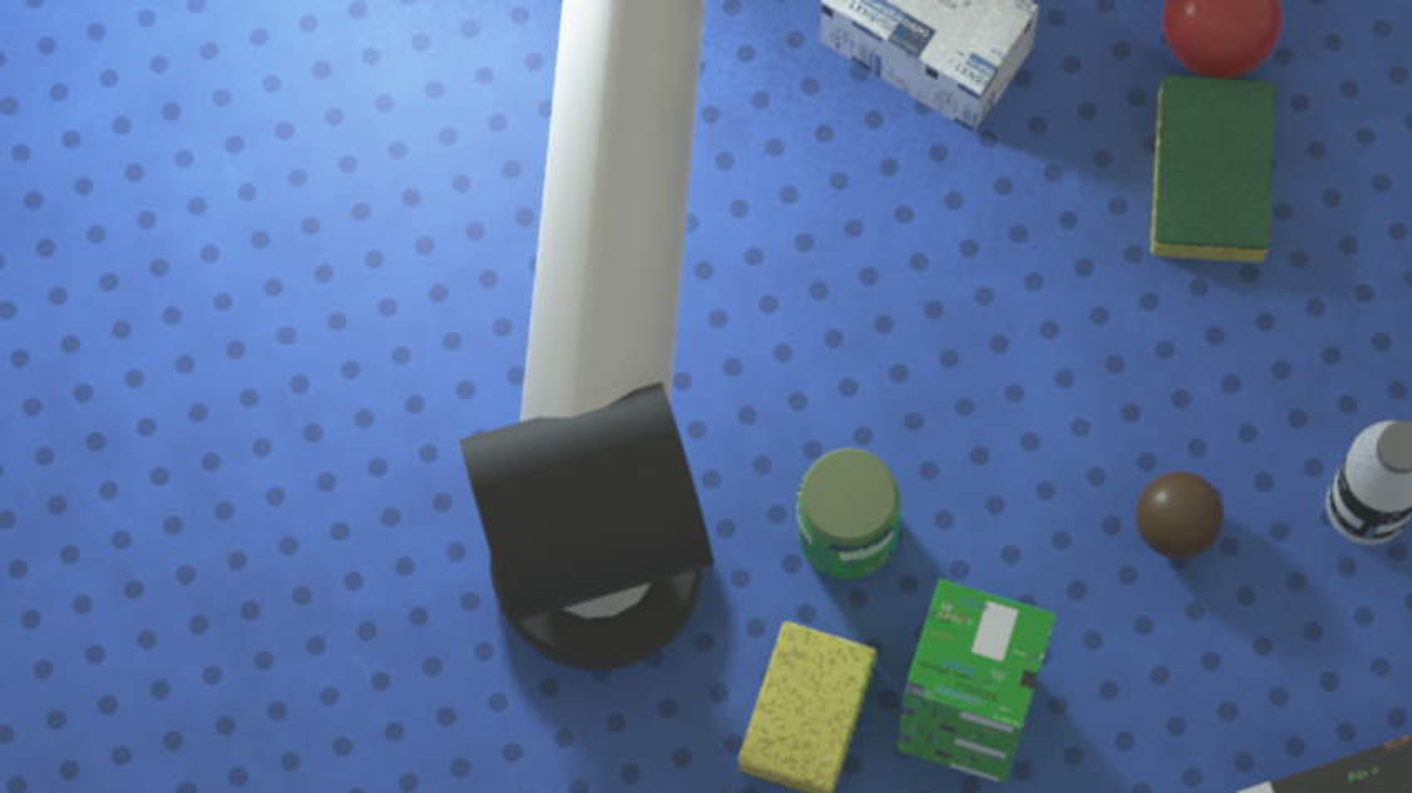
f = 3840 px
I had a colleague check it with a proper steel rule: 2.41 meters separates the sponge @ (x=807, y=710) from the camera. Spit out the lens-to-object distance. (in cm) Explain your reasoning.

Depth = 241.0 cm, as given
No estimate is needed, so the answer is 241.0 cm.
